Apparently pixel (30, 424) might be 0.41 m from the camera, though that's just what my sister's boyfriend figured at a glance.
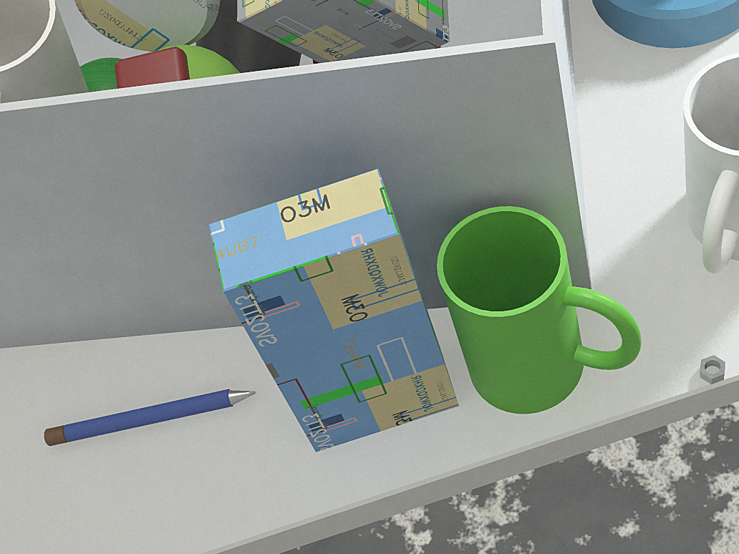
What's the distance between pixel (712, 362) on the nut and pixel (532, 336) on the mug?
Approx. 0.121 m
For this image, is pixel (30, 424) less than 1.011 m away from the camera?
Yes
